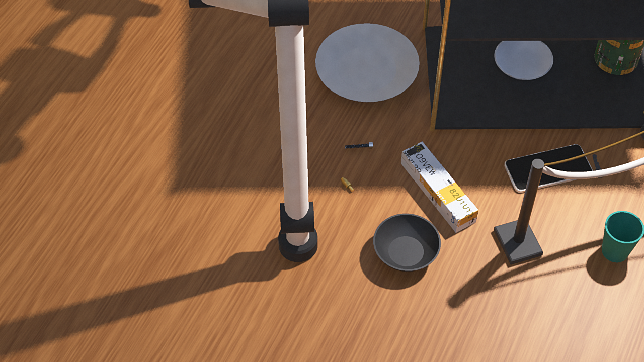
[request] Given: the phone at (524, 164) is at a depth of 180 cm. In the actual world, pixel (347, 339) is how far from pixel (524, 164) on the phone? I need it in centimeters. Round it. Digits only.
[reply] 42
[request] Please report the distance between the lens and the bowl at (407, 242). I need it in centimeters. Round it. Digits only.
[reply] 172
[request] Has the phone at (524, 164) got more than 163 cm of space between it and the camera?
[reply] Yes
